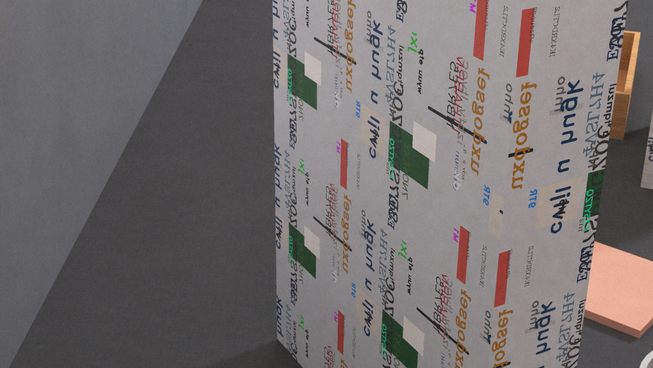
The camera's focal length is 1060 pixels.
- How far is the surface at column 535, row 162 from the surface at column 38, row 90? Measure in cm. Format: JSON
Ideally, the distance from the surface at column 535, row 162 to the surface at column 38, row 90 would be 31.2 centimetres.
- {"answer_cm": 37.7}
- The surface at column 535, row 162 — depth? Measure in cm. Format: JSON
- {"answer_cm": 42.4}
